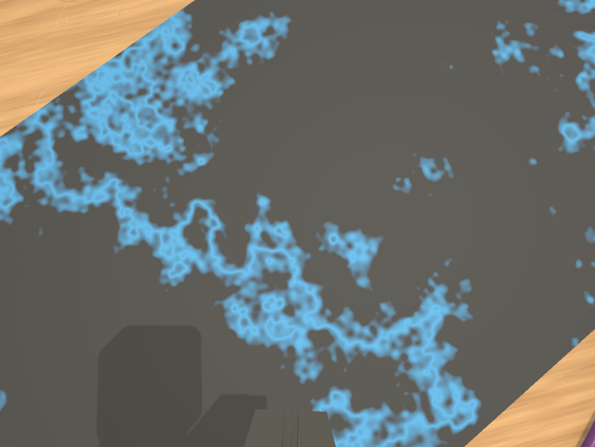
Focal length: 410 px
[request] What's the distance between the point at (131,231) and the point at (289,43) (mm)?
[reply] 103
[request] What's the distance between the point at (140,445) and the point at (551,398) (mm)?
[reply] 155
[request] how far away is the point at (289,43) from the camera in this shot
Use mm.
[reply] 175
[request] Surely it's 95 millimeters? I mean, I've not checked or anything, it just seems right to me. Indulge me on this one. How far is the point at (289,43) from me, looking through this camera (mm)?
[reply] 175
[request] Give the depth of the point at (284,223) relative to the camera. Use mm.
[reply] 164
